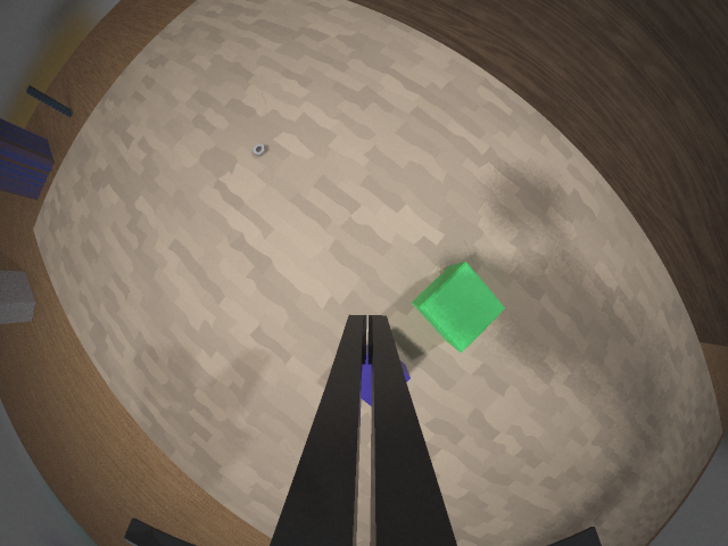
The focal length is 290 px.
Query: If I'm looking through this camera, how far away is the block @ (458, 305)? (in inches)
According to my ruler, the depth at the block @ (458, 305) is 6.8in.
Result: 6.8
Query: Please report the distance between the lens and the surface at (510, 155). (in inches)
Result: 8.5
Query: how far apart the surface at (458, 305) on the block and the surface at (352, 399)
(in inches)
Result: 5.2
